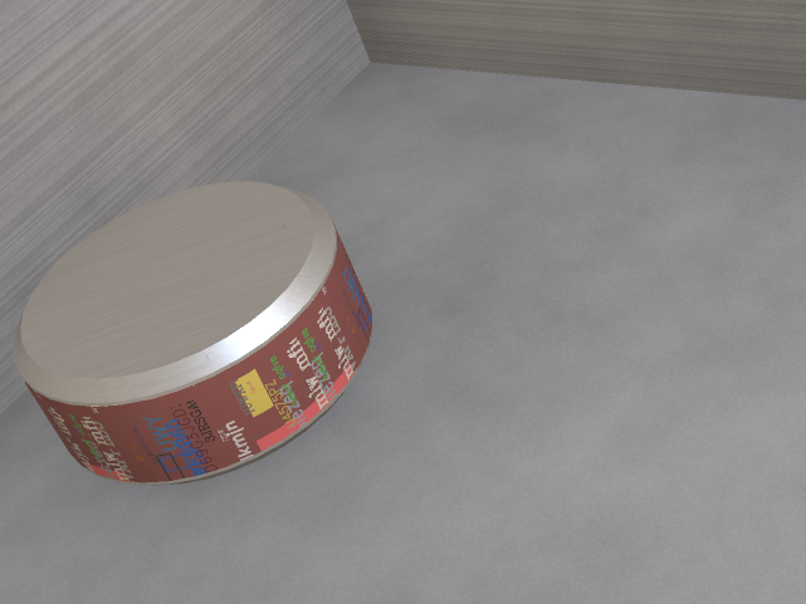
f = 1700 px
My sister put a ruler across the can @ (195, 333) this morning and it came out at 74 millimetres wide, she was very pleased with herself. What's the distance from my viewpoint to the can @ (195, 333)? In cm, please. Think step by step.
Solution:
Actual size ~ 7.4 cm, as given
Opposite edges: (43, 411), (349, 258)
Size in pixels = sqrt((349 - 43)**2 + (411 - 258)**2) = 342 px
Distance from the camera = focal length * actual size / size in pixels = 1700 * 7.4 / 342 = 36.8 cm
